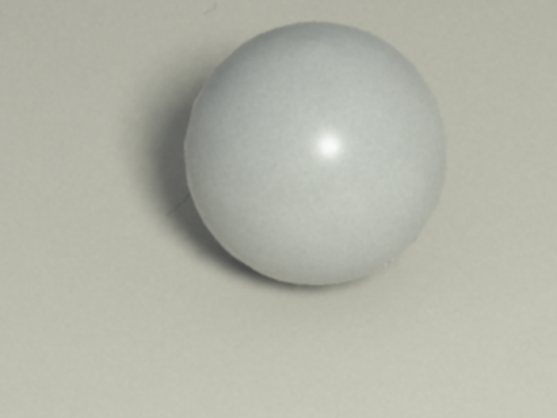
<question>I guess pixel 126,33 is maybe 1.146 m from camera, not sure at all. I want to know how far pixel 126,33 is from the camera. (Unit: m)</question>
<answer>0.817 m or so.</answer>
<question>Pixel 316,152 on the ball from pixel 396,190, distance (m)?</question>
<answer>~0.015 m</answer>
